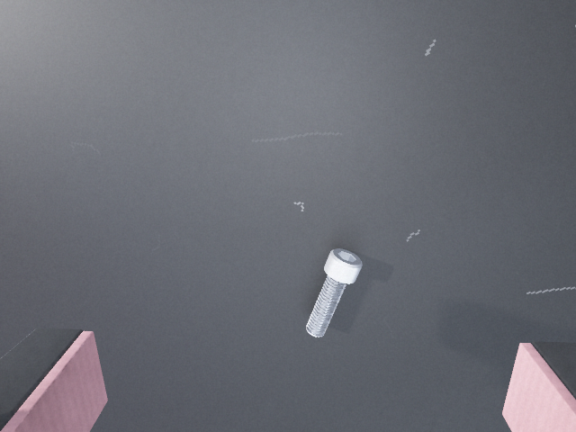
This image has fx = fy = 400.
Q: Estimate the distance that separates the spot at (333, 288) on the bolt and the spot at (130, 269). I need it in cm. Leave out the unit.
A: 8
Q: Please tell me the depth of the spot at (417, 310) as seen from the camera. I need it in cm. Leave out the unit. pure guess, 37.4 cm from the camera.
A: 16
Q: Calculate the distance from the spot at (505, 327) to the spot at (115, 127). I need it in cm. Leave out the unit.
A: 16.5
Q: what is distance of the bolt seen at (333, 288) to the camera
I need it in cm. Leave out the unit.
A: 14.7
